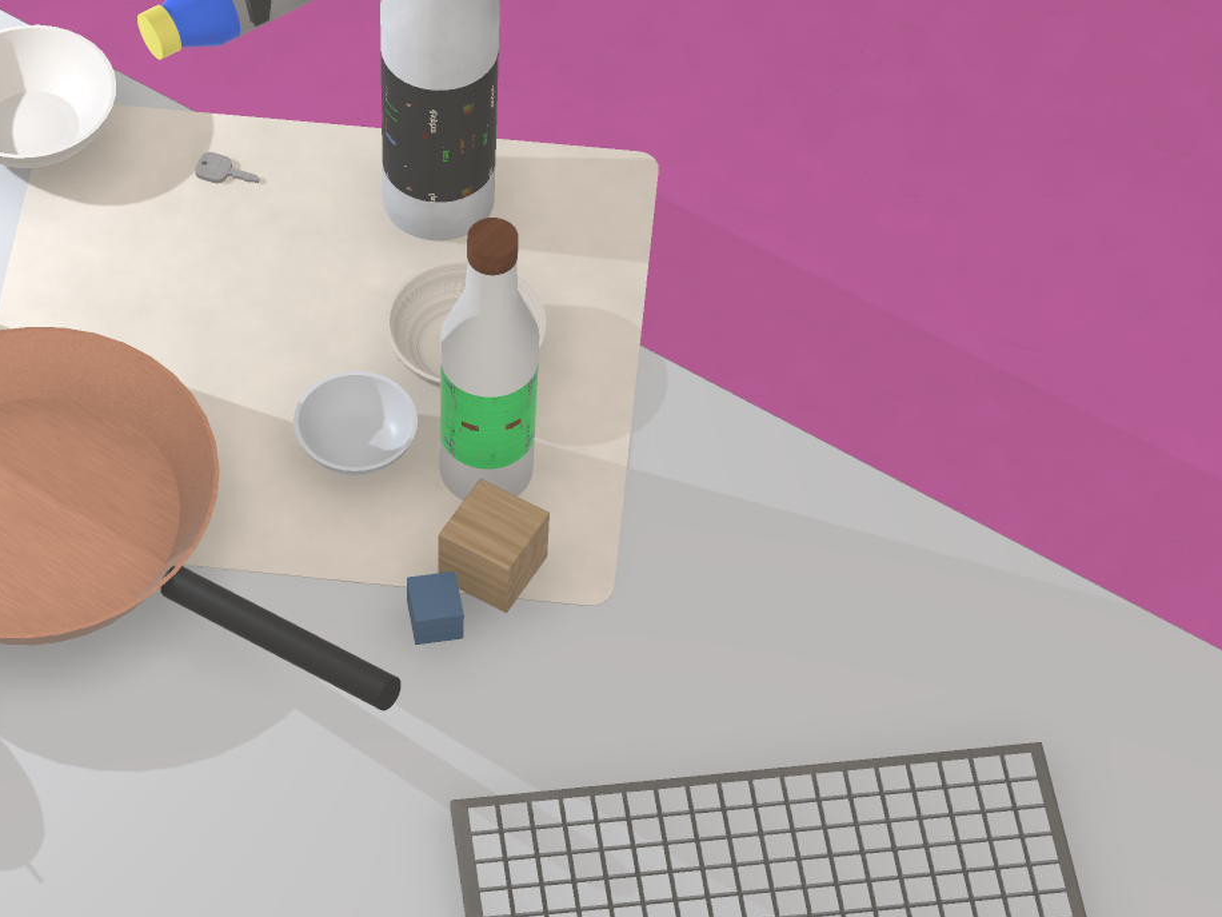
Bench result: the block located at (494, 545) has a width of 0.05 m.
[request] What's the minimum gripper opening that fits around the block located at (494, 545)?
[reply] 0.05 m
